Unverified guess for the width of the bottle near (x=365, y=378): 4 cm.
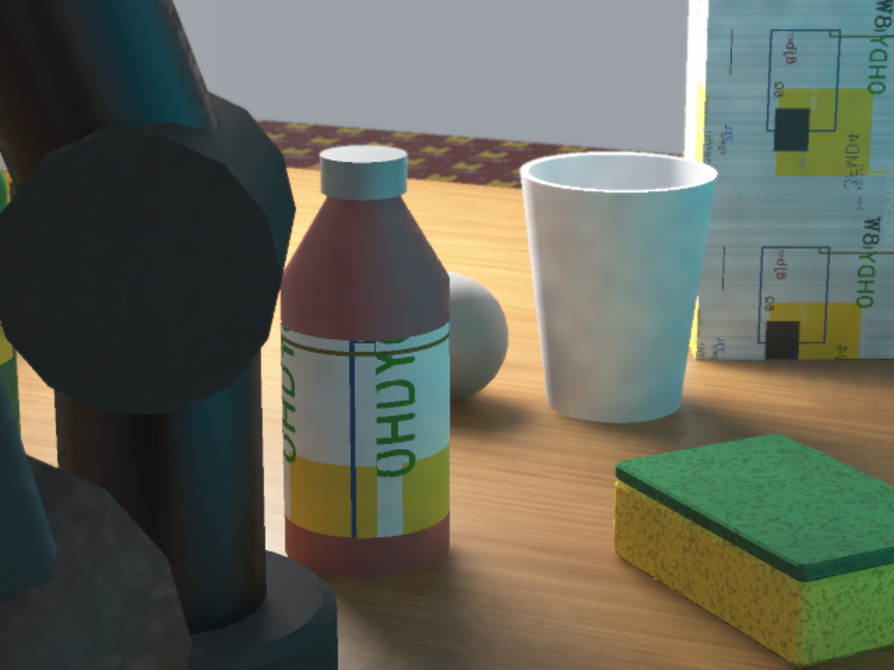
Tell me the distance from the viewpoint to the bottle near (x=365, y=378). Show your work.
Actual size ≈ 5.8 cm
Endpoints: (281, 361), (449, 361)
Size in the image = 449 - 281 = 168 px
Focal length ≈ 2180 px
Distance = focal length * actual size / size in the image = 2180 * 5.8 / 168 = 75.3 cm
